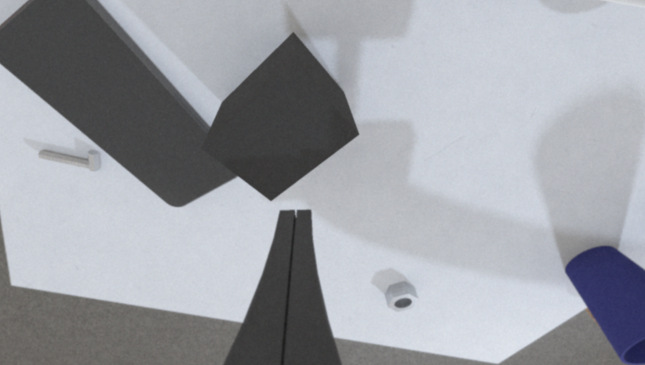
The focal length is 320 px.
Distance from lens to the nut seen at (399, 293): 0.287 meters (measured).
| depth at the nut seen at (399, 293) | 0.287 meters |
